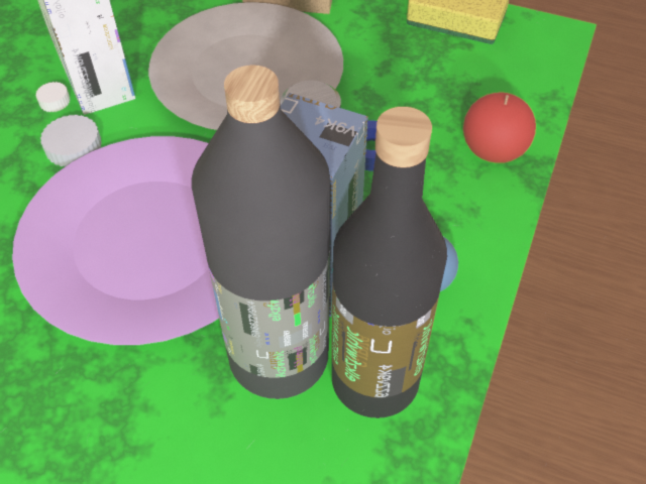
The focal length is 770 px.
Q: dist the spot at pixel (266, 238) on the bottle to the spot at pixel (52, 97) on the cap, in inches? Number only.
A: 19.3
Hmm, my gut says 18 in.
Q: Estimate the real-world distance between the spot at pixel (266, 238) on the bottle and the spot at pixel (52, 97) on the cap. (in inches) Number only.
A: 19.3
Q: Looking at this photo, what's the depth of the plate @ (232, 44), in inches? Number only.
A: 36.1
